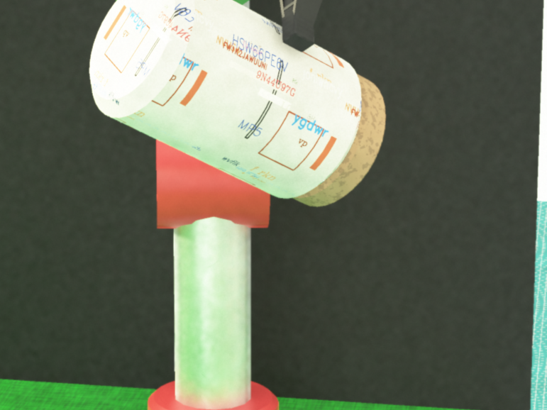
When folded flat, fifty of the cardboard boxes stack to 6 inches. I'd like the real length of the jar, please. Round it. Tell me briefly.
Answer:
Looks like 5 inches.
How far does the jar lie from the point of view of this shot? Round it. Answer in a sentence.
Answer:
It's about 35 inches away.
